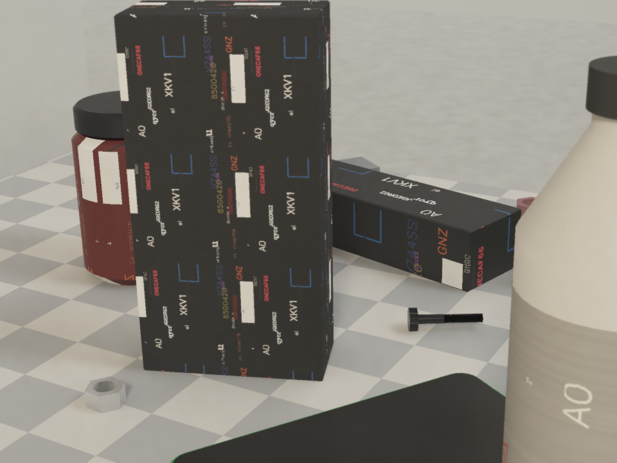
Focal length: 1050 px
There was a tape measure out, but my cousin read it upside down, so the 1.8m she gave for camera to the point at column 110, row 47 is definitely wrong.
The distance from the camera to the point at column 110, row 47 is 4.623m.
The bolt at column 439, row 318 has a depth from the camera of 0.533m.
